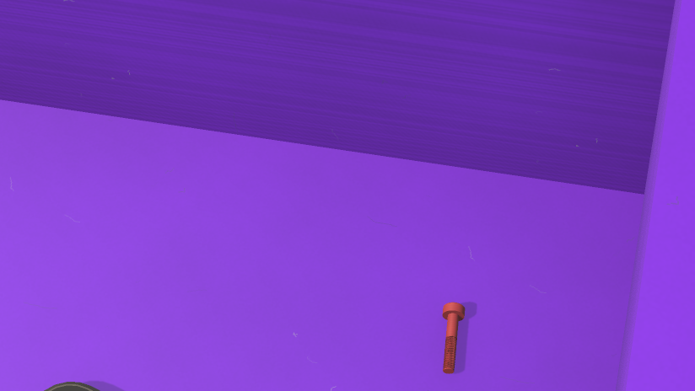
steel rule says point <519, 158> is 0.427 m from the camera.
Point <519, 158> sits 0.427 m from the camera.
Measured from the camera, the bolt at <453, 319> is 0.411 m away.
